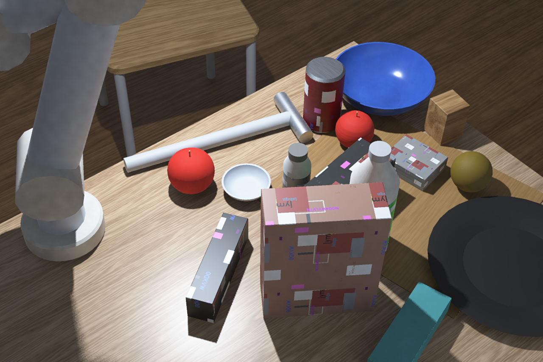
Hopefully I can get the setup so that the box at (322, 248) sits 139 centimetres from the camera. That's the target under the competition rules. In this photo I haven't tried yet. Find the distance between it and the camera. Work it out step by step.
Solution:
True size ≈ 16.4 cm
Opposite edges: (260, 253), (386, 246)
Apparent size = sqrt((386 - 260)^2 + (253 - 246)^2) = 126 px
Focal length ≈ 820 px
Depth = focal length * true size / apparent size = 820 * 16.4 / 126 = 106.7 cm
